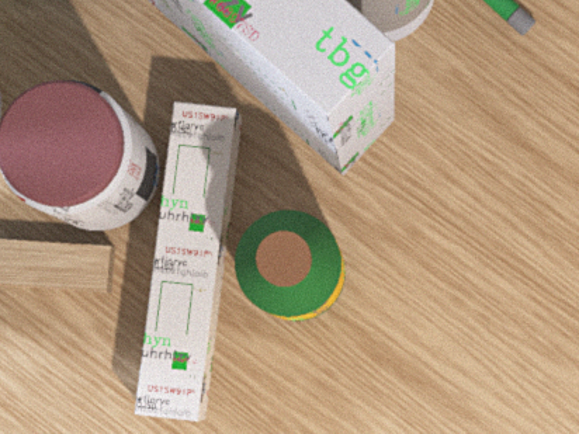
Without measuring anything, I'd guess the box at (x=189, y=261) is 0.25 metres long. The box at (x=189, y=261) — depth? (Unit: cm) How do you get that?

Actual size ≈ 18.8 cm
Edge pixels: (169, 418), (208, 106)
Size in the image = √((208 − 169)² + (418 − 106)²) = 314 px
Focal length ≈ 1900 px
Depth = focal length × actual size ÷ size in the image = 1900 × 18.8 ÷ 314 = 113.8 cm
